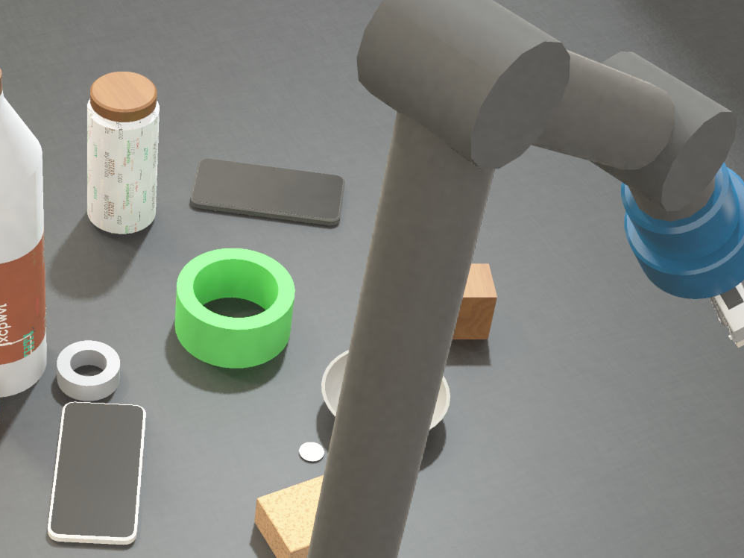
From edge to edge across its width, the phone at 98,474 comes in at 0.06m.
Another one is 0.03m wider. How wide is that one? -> That would be 0.09m.
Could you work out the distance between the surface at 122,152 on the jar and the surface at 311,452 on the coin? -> Straight line: 0.28m.
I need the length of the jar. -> 0.13m.
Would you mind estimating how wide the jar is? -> 0.05m
